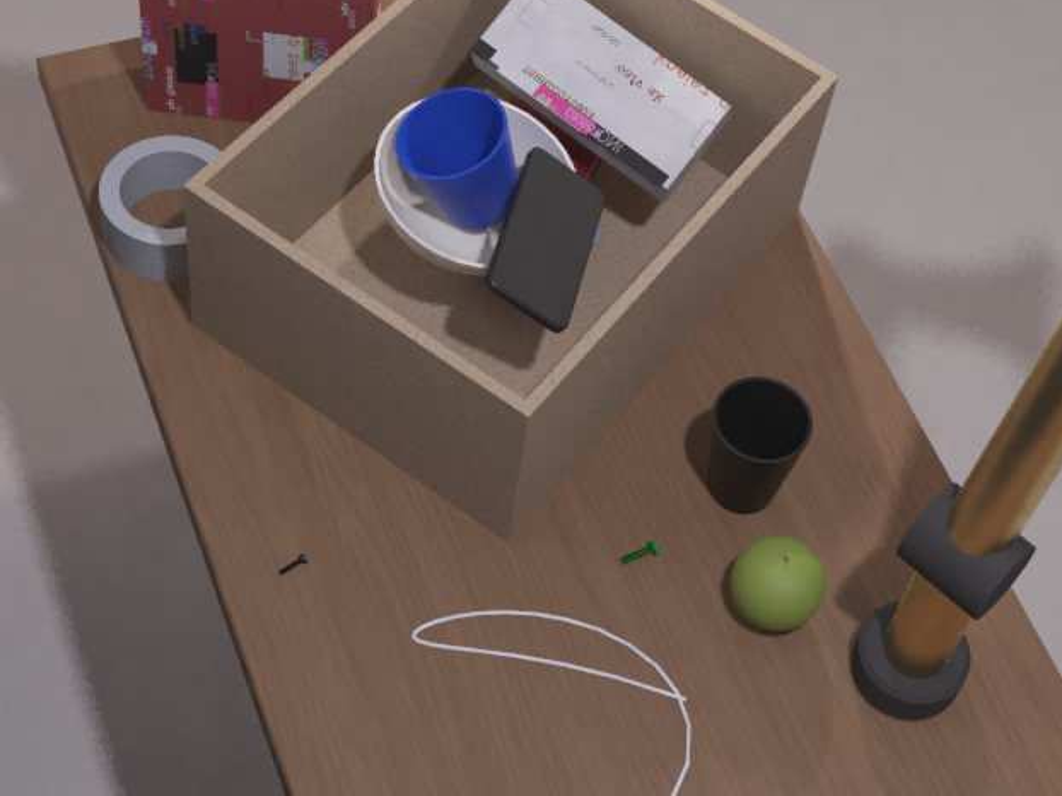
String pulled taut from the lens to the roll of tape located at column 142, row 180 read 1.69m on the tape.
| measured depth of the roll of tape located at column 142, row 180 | 1.69m |
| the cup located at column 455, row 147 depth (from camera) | 1.64m |
